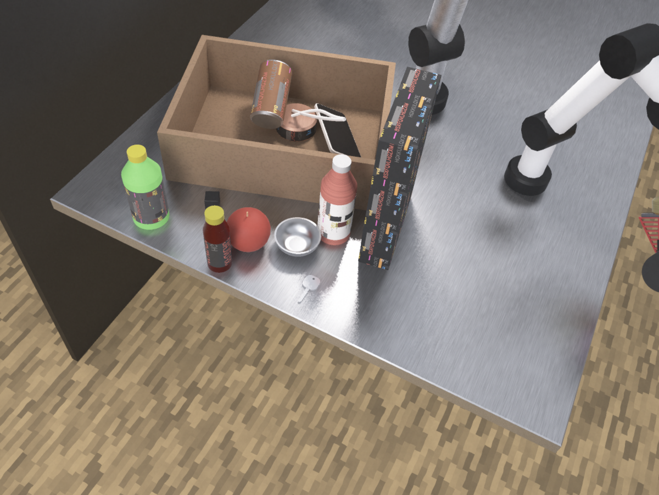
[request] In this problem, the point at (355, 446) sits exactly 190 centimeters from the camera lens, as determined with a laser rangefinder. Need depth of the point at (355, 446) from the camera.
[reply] 190 centimeters
